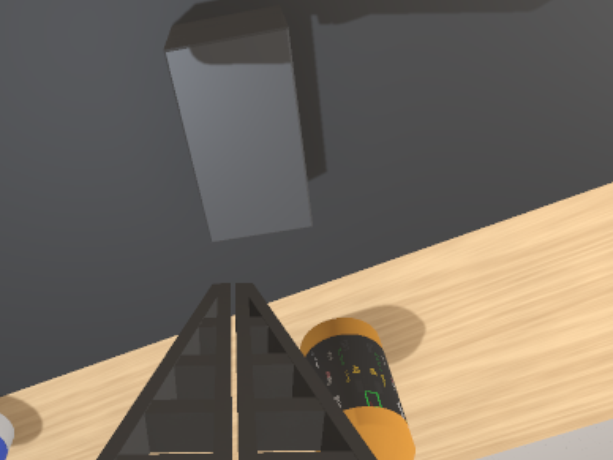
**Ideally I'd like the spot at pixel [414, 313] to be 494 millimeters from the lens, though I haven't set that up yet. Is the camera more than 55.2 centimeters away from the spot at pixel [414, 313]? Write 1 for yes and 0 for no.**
0

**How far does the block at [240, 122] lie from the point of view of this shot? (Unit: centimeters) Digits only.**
23.1

